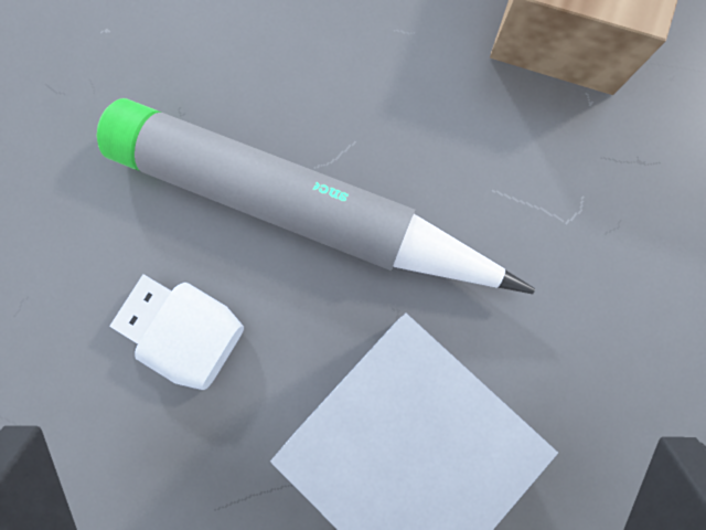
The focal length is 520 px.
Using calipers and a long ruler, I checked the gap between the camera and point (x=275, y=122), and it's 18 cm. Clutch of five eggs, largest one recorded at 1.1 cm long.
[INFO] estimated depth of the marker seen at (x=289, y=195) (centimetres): 15.5
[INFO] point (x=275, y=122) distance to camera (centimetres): 18
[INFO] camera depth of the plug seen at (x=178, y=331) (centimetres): 15.8
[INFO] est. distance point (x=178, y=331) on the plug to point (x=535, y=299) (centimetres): 11.3
